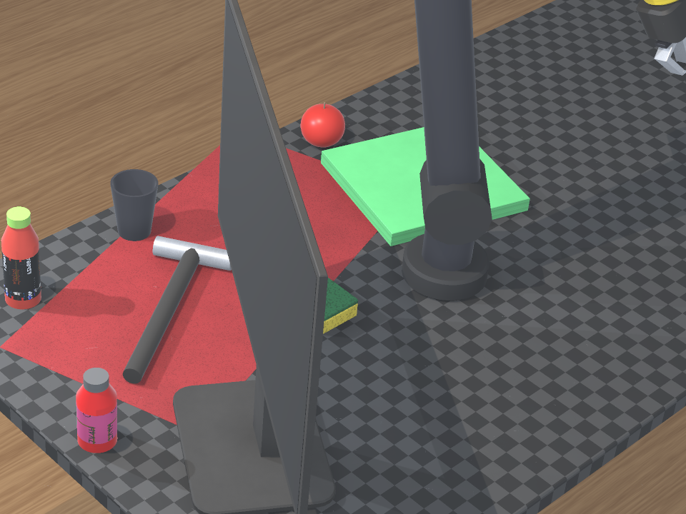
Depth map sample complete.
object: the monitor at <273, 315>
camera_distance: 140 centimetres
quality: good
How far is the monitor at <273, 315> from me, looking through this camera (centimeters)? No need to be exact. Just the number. 140
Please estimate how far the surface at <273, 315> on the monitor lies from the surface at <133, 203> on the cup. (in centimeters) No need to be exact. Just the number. 43
